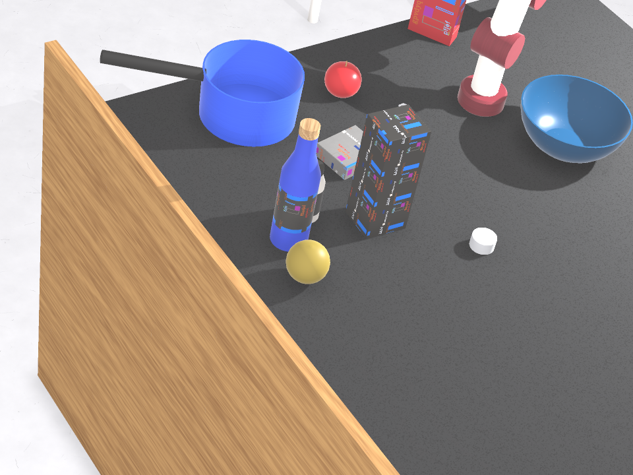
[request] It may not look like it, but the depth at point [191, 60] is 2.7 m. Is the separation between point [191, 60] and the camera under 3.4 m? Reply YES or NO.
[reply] YES
